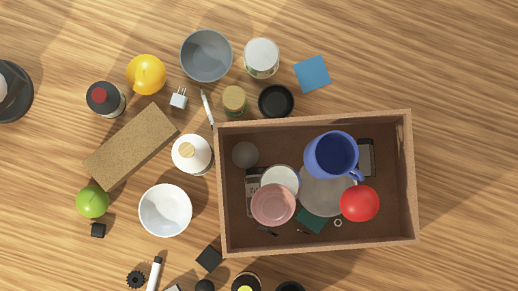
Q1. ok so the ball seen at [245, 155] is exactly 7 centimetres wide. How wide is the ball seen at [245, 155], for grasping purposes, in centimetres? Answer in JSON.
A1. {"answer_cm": 7}

